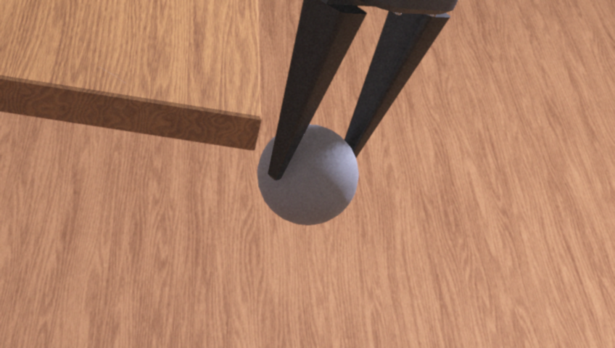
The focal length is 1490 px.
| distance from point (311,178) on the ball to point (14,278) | 134 centimetres |
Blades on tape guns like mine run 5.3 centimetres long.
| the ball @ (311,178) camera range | 80.8 centimetres |
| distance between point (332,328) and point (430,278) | 22.9 centimetres |
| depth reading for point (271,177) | 81.1 centimetres |
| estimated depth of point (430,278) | 228.7 centimetres |
